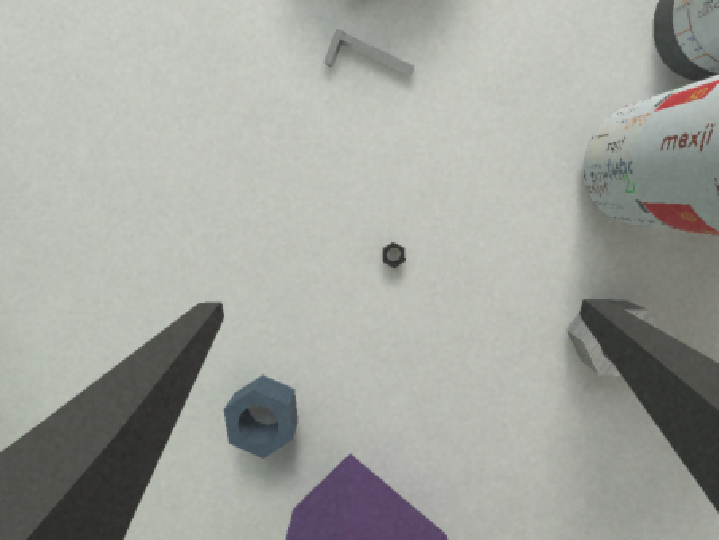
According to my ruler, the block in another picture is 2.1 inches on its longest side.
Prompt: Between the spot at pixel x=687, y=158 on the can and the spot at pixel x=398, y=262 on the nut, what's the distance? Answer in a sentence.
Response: In the real scene, the spot at pixel x=687, y=158 on the can and the spot at pixel x=398, y=262 on the nut are separated by 5.3 inches, point to point.

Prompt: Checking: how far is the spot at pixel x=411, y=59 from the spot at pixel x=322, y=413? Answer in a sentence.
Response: The Euclidean distance from the spot at pixel x=411, y=59 to the spot at pixel x=322, y=413 measures 8.5 inches.

